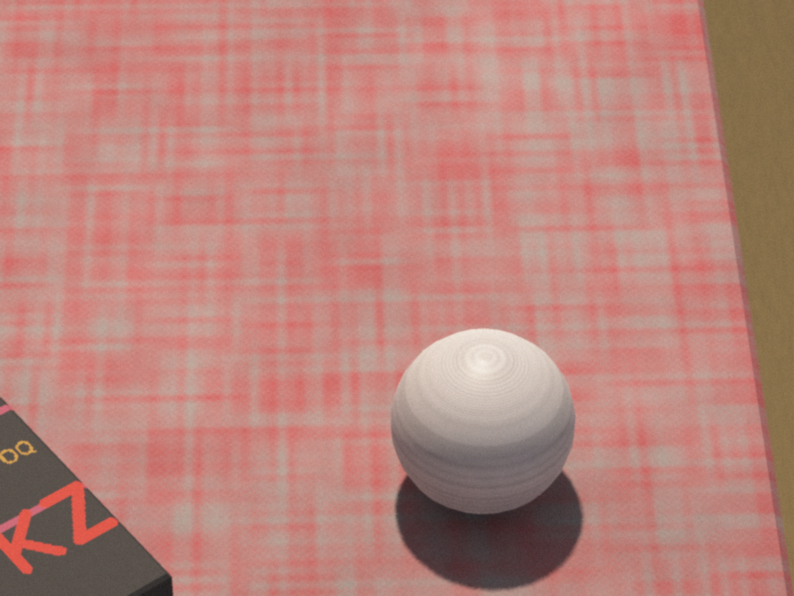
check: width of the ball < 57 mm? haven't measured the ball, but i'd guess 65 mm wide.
Yes.

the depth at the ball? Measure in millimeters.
Close to 723 mm.

